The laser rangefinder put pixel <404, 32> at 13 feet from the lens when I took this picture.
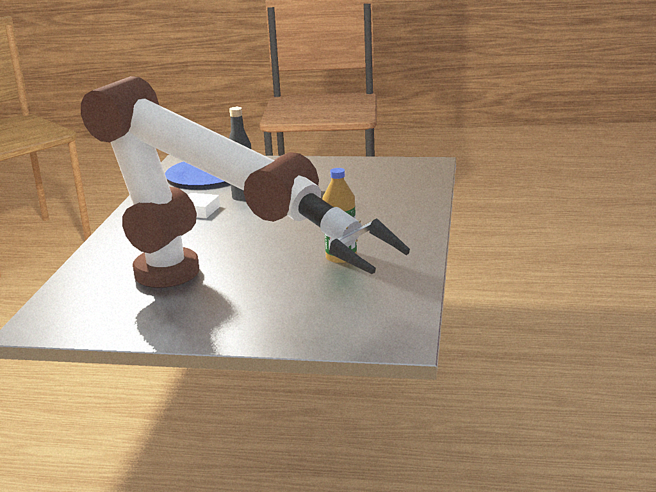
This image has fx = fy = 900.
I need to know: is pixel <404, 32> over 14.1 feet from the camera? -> no
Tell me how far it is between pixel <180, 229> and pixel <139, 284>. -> I get 0.4 feet.
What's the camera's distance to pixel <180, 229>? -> The camera is 5.3 feet from pixel <180, 229>.
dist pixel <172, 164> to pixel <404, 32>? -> Straight line: 6.6 feet.
